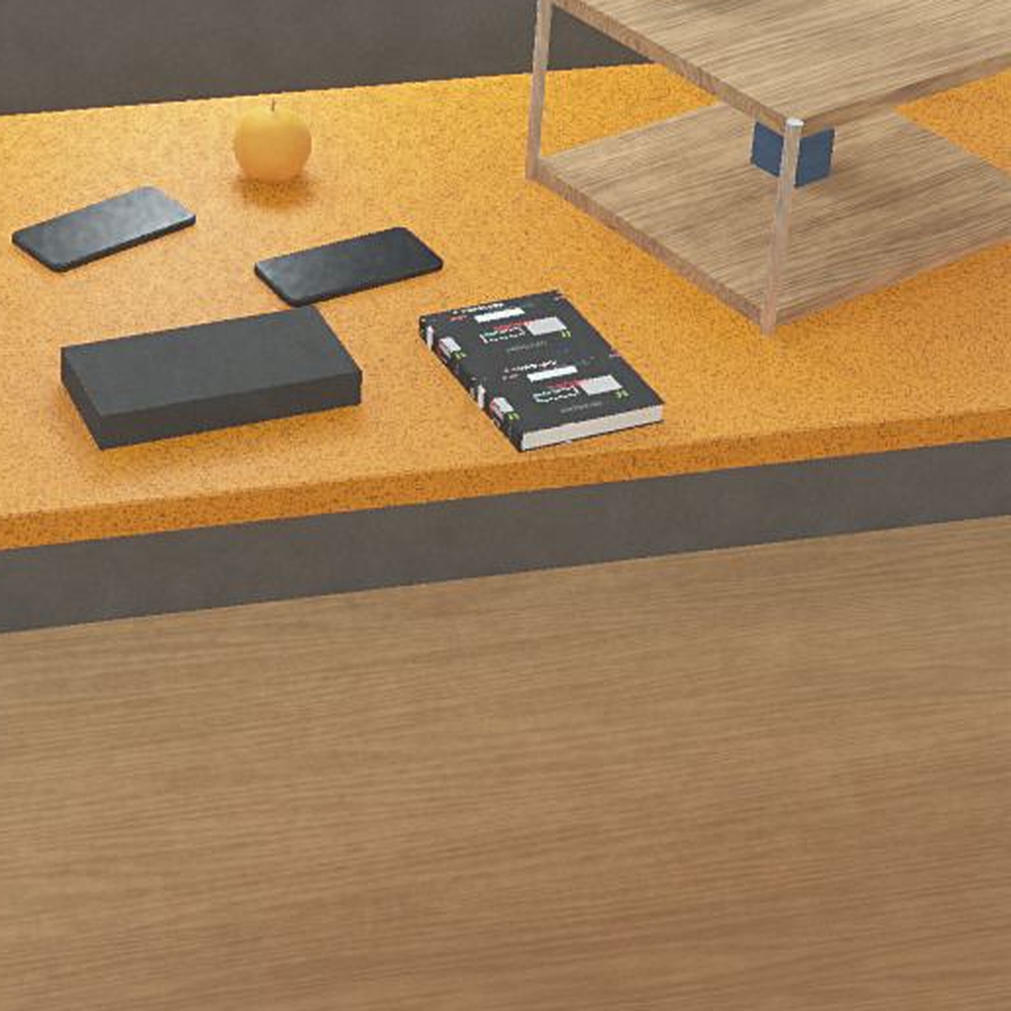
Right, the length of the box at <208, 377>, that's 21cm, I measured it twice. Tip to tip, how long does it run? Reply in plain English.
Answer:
21cm.
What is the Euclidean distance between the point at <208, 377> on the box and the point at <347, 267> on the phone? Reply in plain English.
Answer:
Straight line: 23cm.
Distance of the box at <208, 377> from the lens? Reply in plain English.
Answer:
216cm.
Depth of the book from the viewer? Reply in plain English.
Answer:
220cm.
